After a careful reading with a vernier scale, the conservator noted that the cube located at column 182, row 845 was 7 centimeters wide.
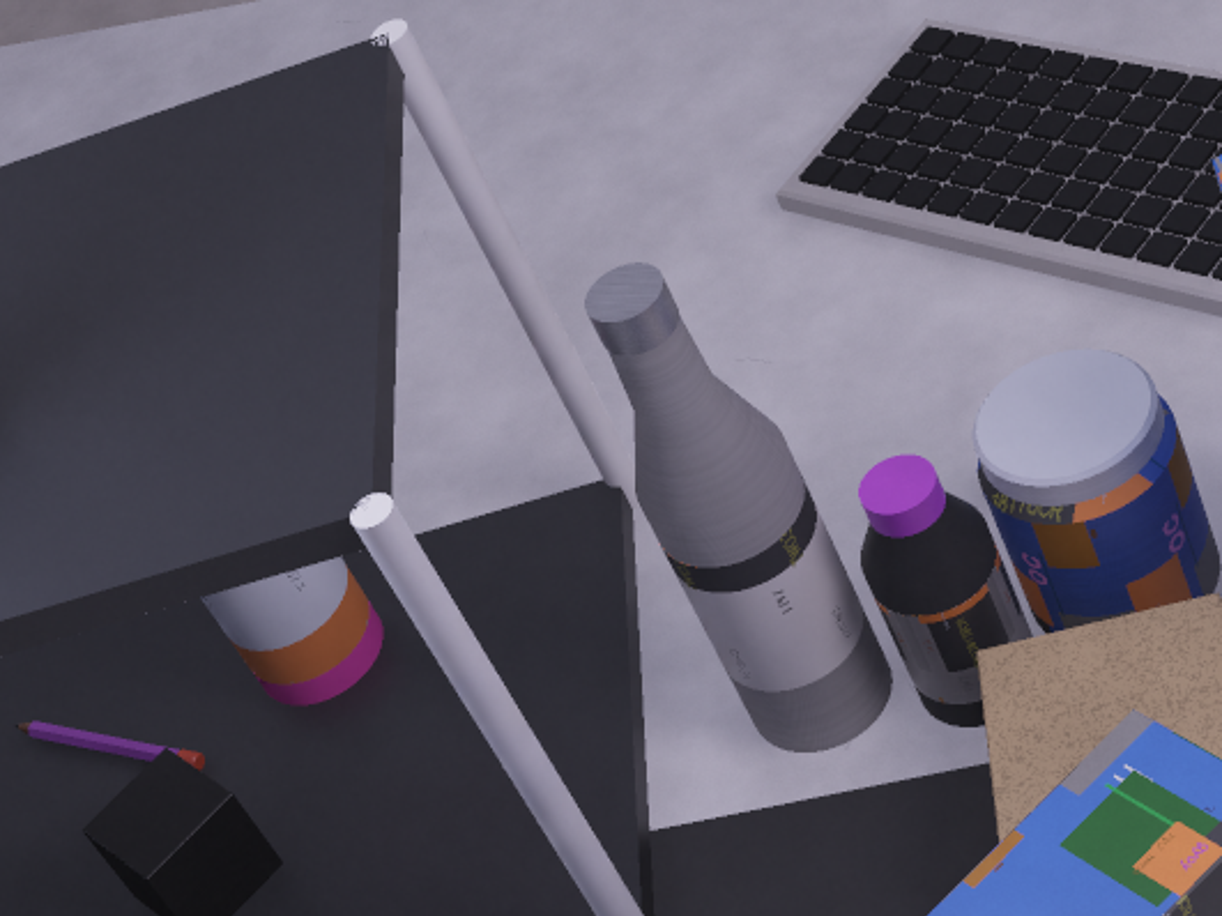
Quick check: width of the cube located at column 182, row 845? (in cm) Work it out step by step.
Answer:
Actual size ≈ 7.0 cm (from the question)
So the width is 7.0 cm.
